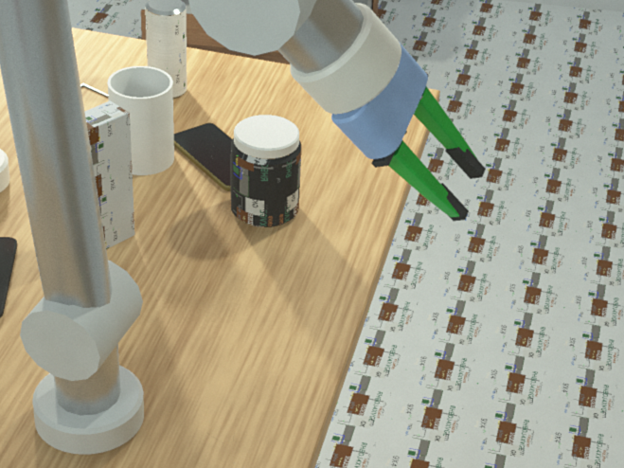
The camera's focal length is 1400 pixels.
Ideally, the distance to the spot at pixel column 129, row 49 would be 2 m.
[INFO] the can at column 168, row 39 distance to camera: 1.89 m
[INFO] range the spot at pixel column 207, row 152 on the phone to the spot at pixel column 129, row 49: 0.3 m
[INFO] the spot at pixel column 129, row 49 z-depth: 2.05 m
